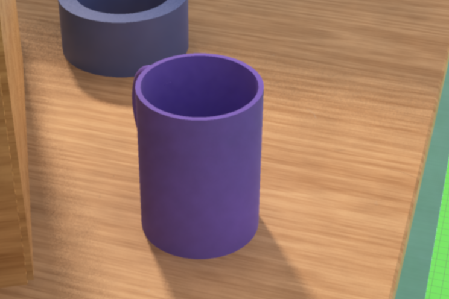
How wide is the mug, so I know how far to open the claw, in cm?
7.2cm
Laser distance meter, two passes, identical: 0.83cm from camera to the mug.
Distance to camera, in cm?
About 54.5cm, going by the photo. Is 0.83cm a typo?
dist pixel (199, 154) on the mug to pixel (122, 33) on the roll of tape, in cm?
22.4cm
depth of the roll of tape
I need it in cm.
74.3cm
